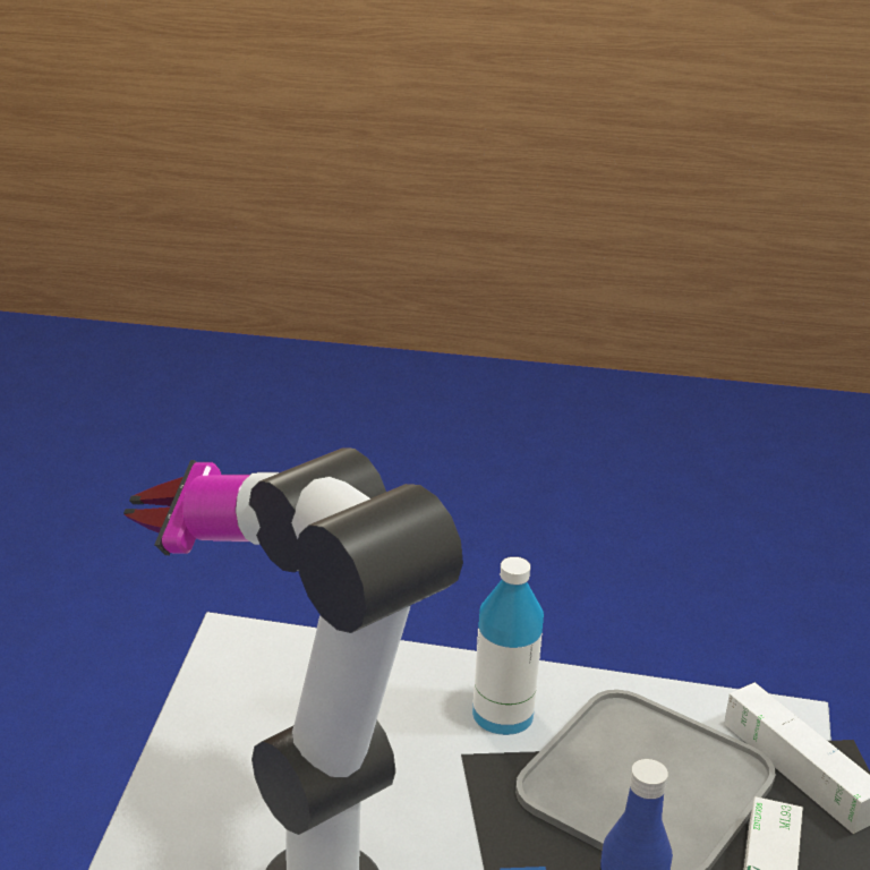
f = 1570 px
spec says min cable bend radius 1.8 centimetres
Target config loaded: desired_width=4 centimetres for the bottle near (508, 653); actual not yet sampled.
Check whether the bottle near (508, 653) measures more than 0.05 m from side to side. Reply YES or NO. YES
